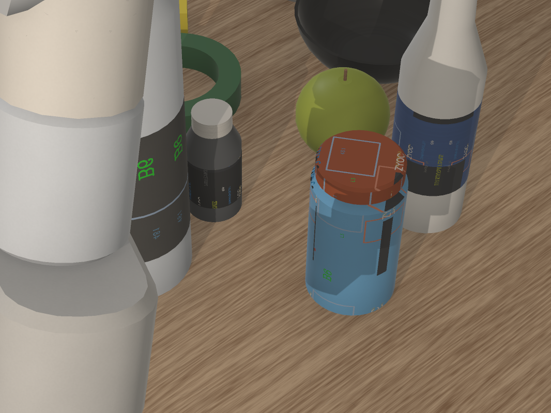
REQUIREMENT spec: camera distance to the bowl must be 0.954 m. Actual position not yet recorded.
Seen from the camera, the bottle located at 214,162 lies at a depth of 0.852 m.
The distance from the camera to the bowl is 1.058 m.
